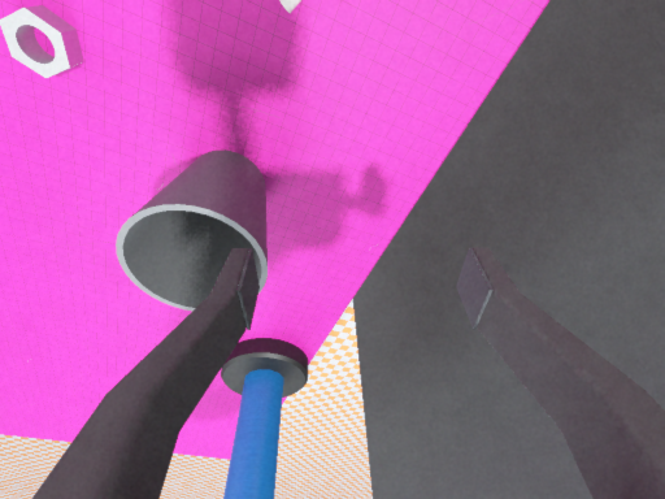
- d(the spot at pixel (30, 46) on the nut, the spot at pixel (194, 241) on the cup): 122 mm
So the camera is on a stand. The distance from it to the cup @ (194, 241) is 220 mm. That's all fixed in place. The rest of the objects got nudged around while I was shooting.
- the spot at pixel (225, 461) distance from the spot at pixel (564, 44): 2946 mm
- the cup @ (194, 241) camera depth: 220 mm
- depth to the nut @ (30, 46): 174 mm
